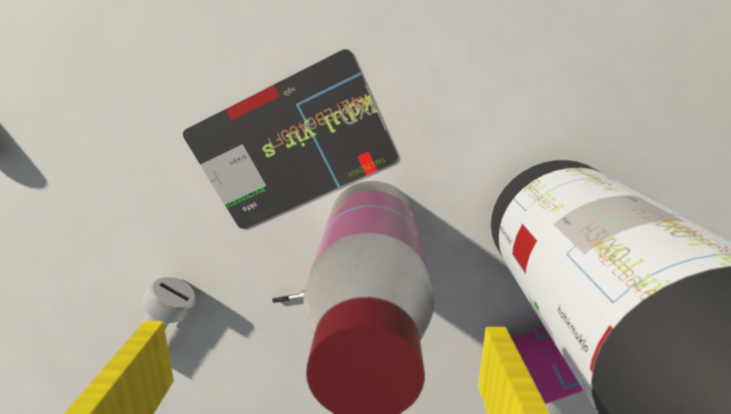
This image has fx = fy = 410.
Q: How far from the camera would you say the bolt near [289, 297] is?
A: ~0.21 m
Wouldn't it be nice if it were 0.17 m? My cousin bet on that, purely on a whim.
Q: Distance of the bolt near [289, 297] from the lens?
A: ~0.21 m
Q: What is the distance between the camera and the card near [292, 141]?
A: ~0.185 m
